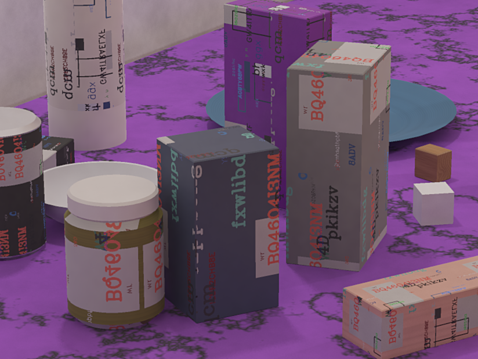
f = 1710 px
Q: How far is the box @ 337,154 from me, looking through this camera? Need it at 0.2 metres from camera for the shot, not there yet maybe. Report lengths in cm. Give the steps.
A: True size ≈ 18.4 cm
Endpoints: (333, 268), (339, 42)
Size in pixels = sqrt((339 - 333)^2 + (268 - 42)^2) = 226 px
Distance = focal length * true size / size in pixels = 1710 * 18.4 / 226 = 139.2 cm
